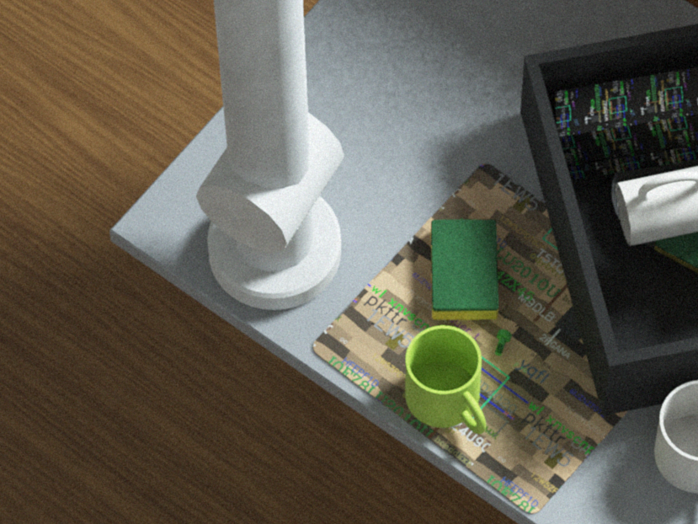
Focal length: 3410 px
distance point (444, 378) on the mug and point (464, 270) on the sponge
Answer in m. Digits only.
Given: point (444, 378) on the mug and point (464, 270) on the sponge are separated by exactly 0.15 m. 0.15
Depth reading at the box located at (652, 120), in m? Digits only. 4.46
